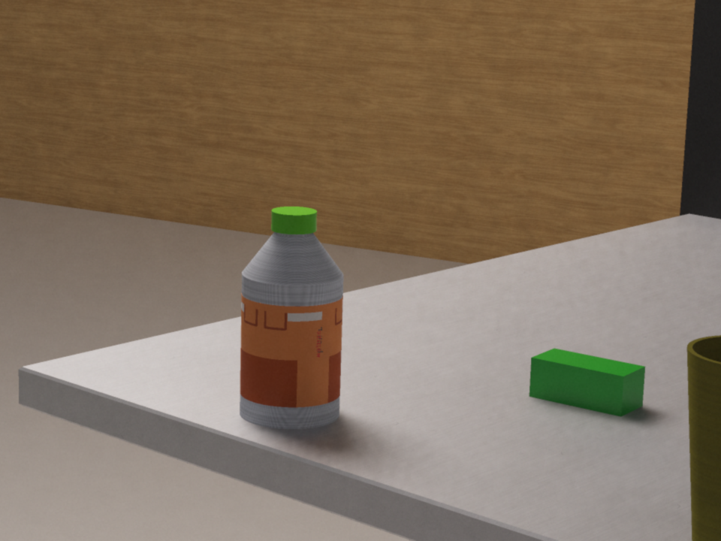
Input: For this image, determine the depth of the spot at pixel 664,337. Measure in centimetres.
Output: 144.6cm
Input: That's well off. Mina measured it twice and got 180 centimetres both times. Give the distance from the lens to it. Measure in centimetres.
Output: 180cm
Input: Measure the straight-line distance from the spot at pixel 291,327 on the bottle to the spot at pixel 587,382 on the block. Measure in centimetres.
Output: 27.4cm
